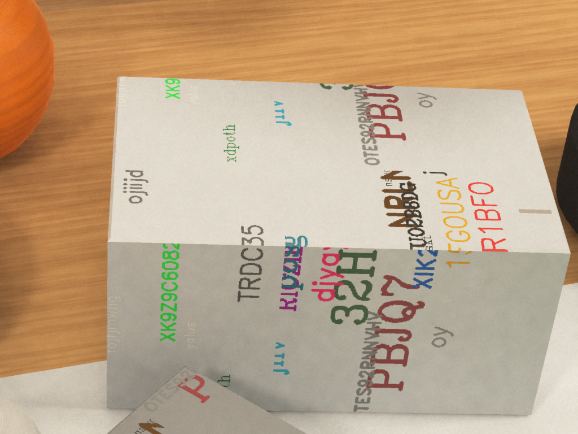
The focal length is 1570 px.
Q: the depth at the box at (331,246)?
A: About 17 in
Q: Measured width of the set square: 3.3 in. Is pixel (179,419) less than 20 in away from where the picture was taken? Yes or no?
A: Yes
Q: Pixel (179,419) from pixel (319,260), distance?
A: About 2 in
